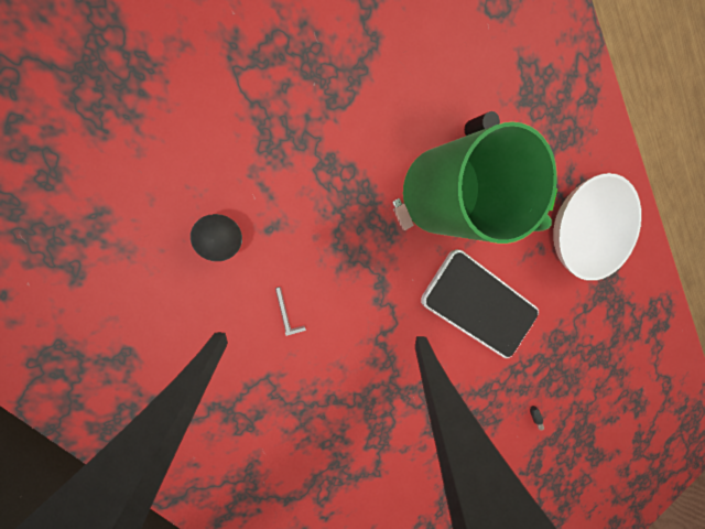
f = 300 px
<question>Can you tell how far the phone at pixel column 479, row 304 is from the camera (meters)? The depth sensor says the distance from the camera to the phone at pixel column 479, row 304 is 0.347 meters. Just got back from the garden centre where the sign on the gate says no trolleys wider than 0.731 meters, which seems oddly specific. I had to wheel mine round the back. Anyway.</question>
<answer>It's 0.347 meters away.</answer>
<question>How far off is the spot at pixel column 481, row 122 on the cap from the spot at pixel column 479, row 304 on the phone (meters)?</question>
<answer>Straight line: 0.193 meters.</answer>
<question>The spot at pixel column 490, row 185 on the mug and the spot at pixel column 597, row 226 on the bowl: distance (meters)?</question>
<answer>I get 0.186 meters.</answer>
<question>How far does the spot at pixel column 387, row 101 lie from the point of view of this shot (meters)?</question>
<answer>The camera is 0.286 meters from the spot at pixel column 387, row 101.</answer>
